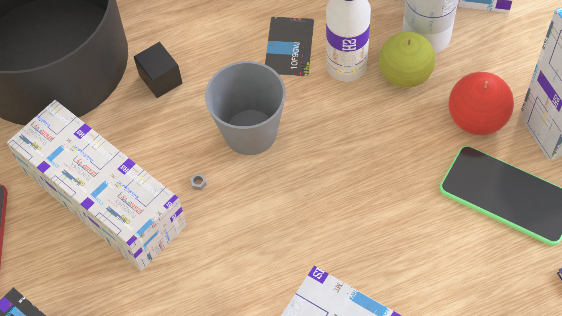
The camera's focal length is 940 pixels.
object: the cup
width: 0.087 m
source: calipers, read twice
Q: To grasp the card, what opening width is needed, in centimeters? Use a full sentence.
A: The span of the card from edge to edge is 5.3 centimeters.
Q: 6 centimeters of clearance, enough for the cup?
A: No
